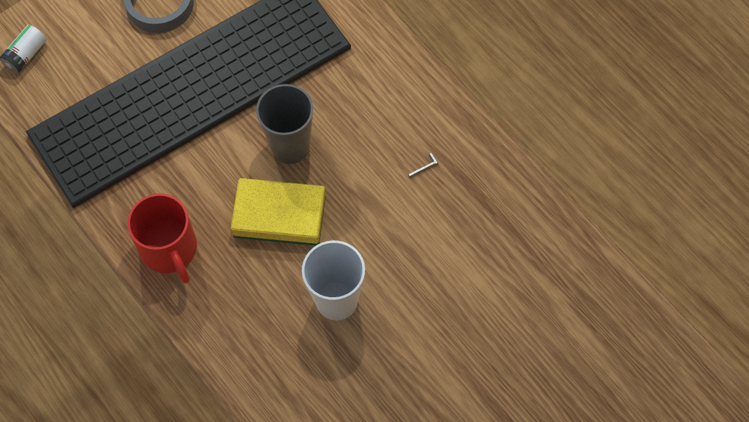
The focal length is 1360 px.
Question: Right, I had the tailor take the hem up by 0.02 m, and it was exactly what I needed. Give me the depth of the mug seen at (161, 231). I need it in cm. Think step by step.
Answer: Actual size ≈ 7.2 cm
Opposite edges: (137, 250), (193, 230)
Size in pixels = sqrt((193 - 137)^2 + (250 - 230)^2) = 59 px
Distance from the camera = focal length * actual size / size in pixels = 1360 * 7.2 / 59 = 166.0 cm
